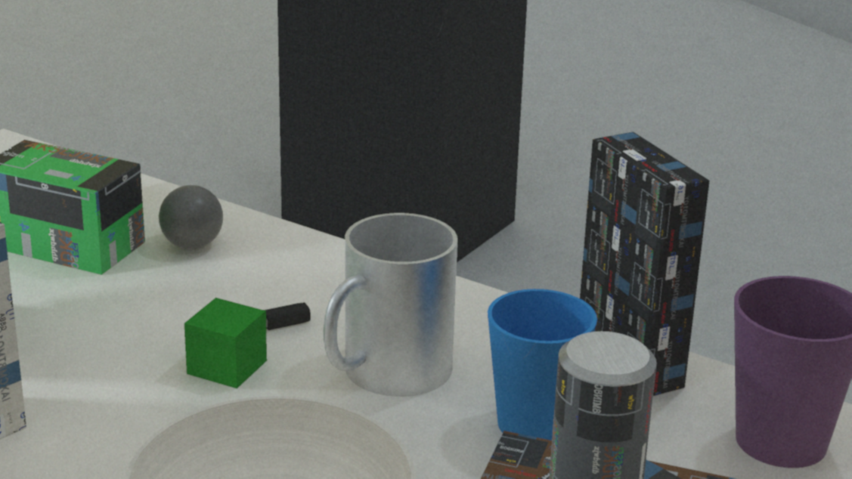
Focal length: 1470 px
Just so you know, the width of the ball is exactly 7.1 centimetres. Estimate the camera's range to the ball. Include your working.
Actual size = 7.1 cm (from the question)
Edges: (159, 217), (222, 217)
Apparent size = 222 − 159 = 63 px
Depth = focal length × actual size / apparent size = 1470 × 7.1 / 63 = 165.7 cm
